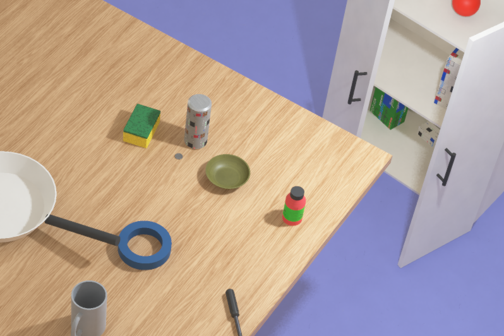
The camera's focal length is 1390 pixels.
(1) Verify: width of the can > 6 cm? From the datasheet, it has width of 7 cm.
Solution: yes
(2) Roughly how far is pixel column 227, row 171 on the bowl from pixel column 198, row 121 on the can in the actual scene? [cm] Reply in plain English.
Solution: The 3D distance between pixel column 227, row 171 on the bowl and pixel column 198, row 121 on the can comes to 18 cm.
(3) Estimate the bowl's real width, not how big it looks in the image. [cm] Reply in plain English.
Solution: The span of the bowl from edge to edge is 13 cm.
